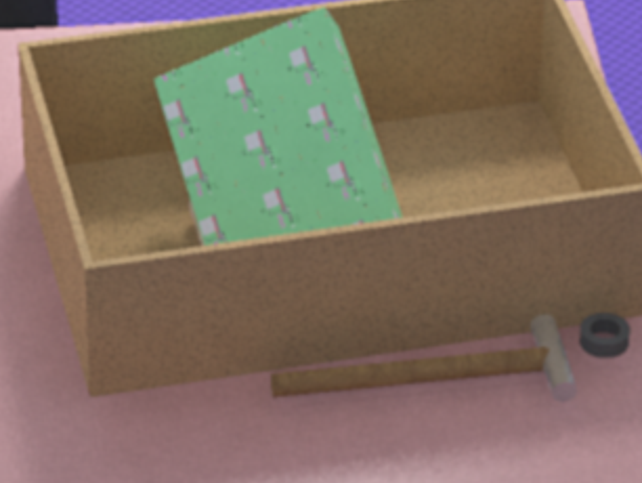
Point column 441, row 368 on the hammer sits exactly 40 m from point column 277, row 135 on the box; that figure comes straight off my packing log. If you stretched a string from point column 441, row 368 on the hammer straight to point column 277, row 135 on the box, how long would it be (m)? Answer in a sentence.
I think there's been a mix-up: it looks like 0.31 m, not 40 m.
